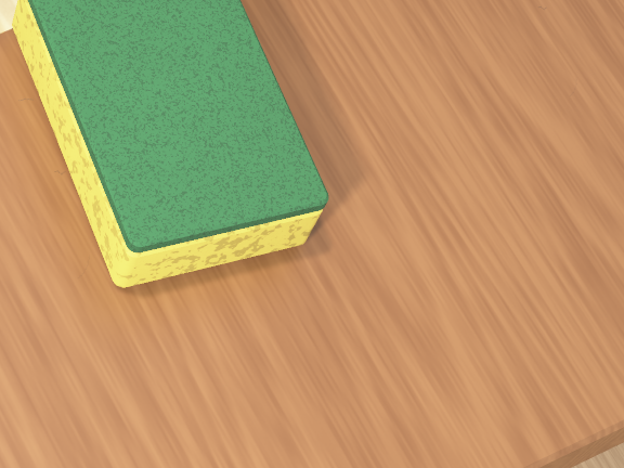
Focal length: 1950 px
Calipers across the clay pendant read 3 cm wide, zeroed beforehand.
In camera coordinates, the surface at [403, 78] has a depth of 72 cm.
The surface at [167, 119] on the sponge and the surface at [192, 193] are 3 cm apart.
